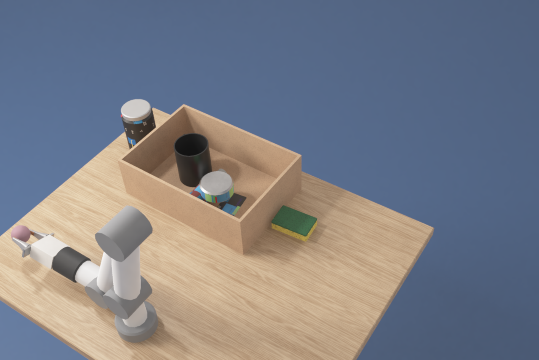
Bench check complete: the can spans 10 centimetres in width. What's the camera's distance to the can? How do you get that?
Real span ≈ 10.0 cm (your figure)
Edge pixels: (200, 189), (233, 184)
Span in pixels = √((233 − 200)² + (189 − 184)²) = 33 px
Focal length ≈ 650 px
Depth = focal length × real span ÷ span in pixels = 650 × 10.0 ÷ 33 = 197.0 cm
